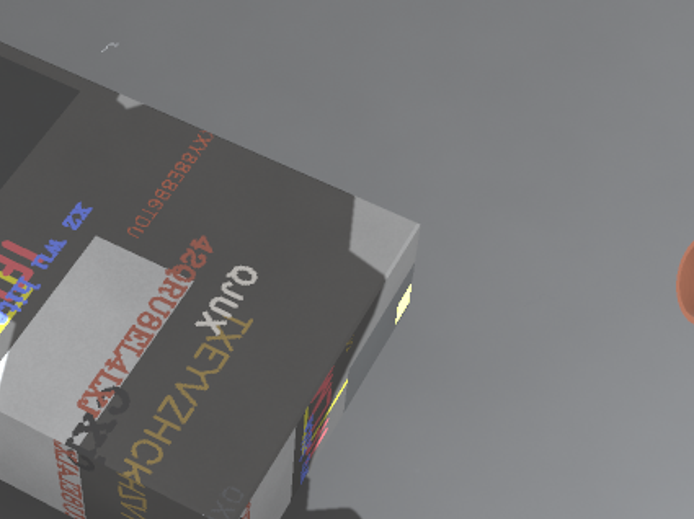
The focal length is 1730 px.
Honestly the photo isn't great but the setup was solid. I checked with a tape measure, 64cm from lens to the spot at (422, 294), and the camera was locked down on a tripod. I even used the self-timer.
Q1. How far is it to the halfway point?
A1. 32cm

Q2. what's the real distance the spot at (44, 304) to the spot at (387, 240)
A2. 11.7cm

